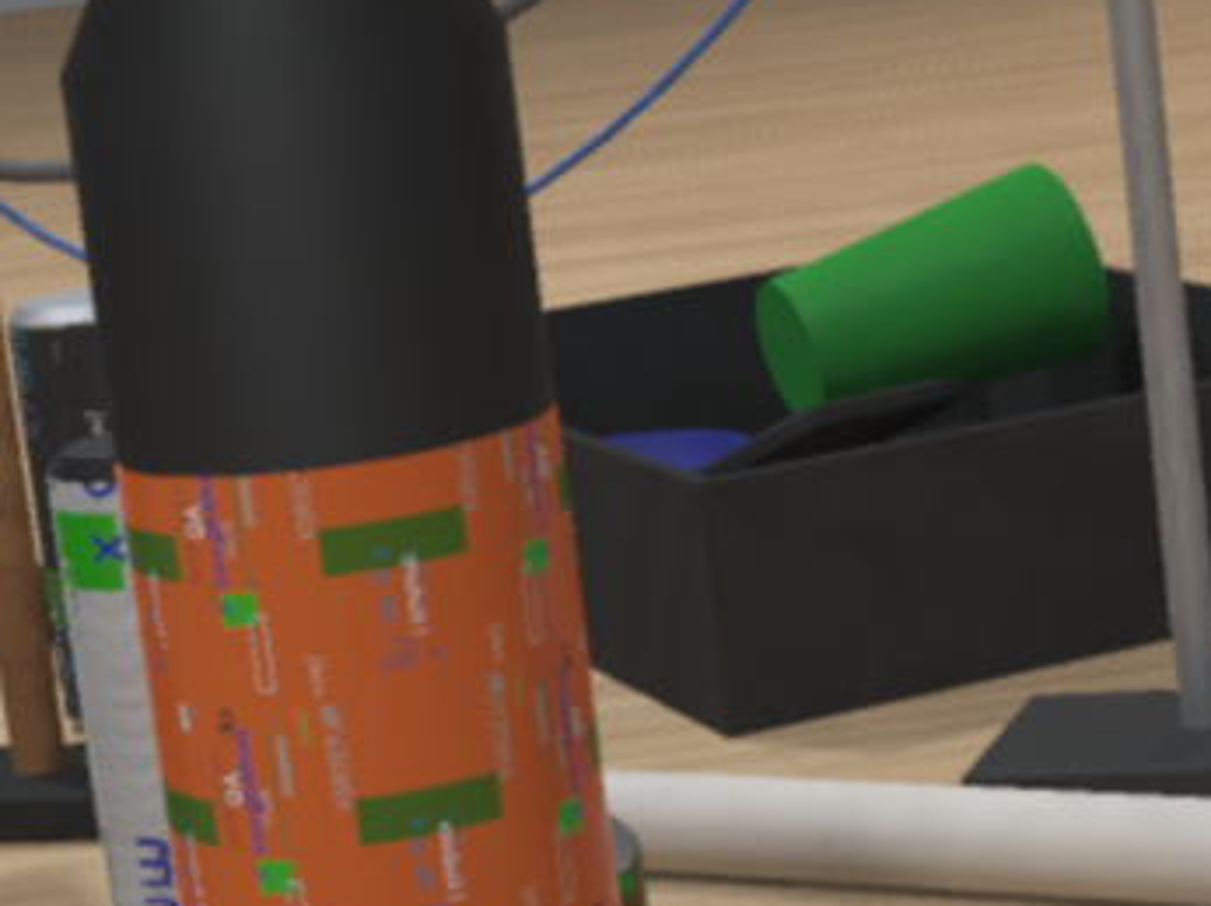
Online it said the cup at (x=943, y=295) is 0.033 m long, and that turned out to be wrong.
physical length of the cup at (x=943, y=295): 0.121 m
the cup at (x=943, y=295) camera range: 1.349 m
